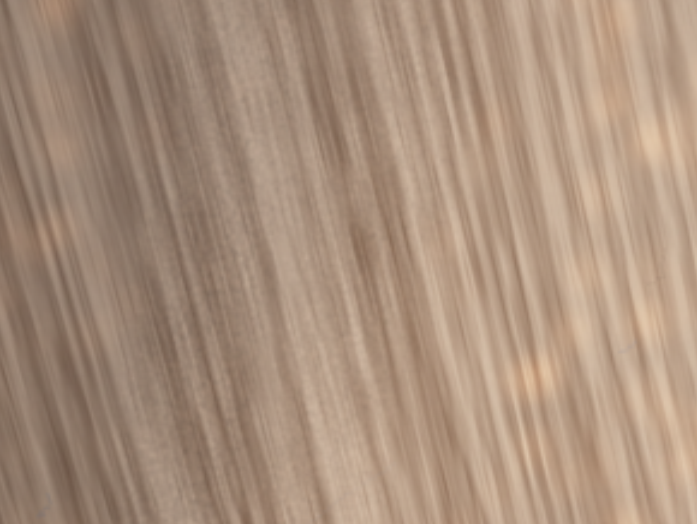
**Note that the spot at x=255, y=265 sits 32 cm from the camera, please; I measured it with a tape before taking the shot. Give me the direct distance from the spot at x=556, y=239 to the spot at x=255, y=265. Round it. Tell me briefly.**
I get 7 cm.

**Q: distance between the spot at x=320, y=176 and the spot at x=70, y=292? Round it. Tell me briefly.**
It comes to 7 cm.

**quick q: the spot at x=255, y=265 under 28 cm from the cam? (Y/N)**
N

